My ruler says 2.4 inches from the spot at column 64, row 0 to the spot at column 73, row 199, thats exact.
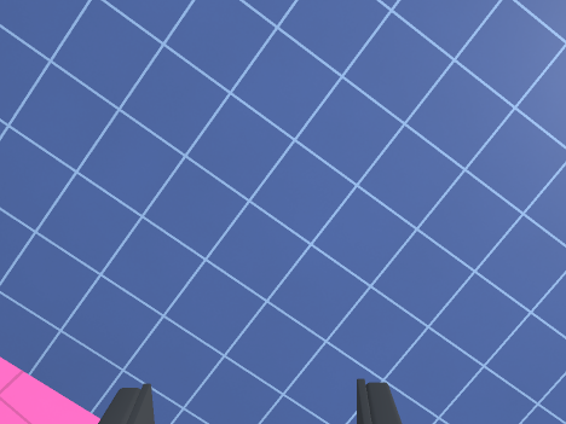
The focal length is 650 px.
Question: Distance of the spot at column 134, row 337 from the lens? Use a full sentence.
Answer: The range from the camera to the spot at column 134, row 337 is 8.8 inches.

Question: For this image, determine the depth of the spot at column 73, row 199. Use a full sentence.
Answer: The spot at column 73, row 199 sits 8.3 inches from the camera.

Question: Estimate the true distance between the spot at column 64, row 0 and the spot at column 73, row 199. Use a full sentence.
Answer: The segment joining the spot at column 64, row 0 and the spot at column 73, row 199 has a length of 2.4 inches.

